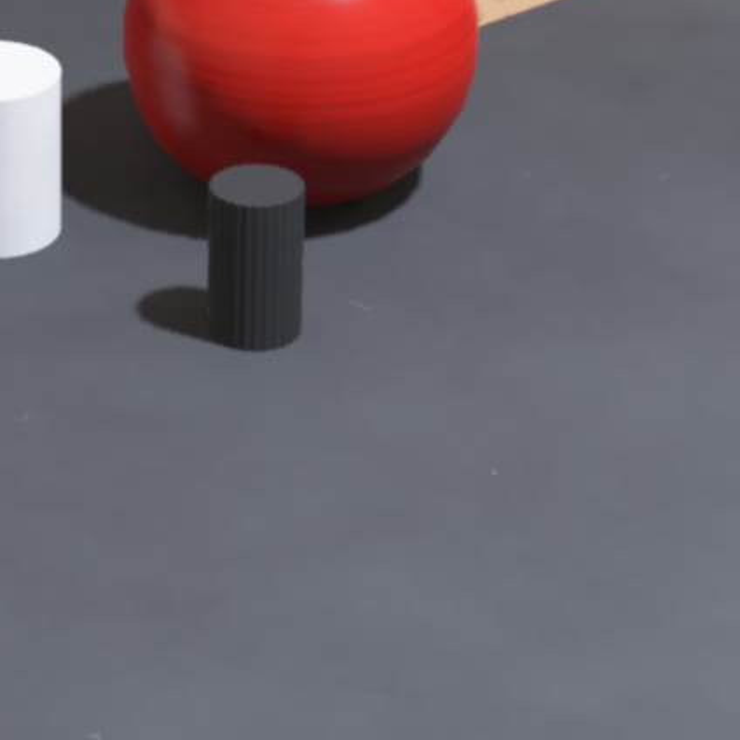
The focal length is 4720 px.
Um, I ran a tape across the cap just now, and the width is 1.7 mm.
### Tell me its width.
It looks closer to 1.7 cm, so I'd double-check that 1.7 mm.

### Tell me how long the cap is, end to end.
I'd put the cap at 3.4 cm.

